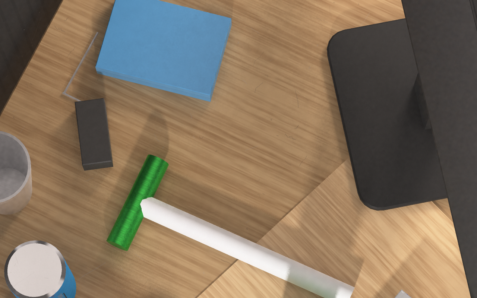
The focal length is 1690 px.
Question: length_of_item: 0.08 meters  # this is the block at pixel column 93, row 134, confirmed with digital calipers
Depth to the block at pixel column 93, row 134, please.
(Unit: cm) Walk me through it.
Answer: True size ≈ 8.0 cm (from the question)
Edges: (89, 99), (98, 168)
Size in the image = √((98 − 89)² + (168 − 99)²) = 70 px
Depth = focal length × true size ÷ size in the image = 1690 × 8.0 ÷ 70 = 193.1 cm
